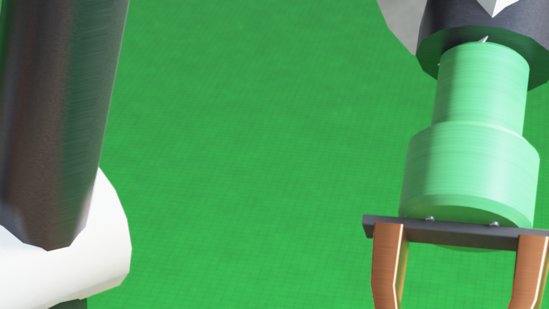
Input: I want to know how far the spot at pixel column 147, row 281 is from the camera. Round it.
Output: about 251cm
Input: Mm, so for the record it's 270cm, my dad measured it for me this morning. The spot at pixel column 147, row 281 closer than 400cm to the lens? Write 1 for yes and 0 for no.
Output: 1
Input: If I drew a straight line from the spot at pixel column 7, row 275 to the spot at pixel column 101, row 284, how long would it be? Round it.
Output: about 9cm
